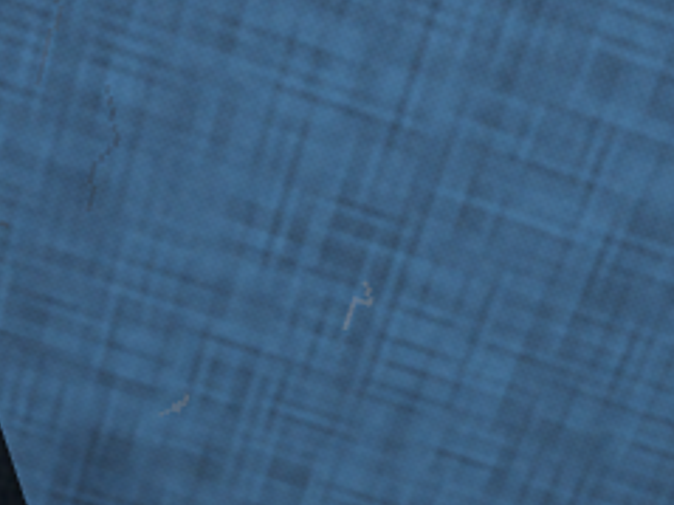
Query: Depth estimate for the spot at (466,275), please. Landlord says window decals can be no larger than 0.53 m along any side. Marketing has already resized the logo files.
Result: 0.125 m
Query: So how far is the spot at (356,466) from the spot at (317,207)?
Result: 0.034 m
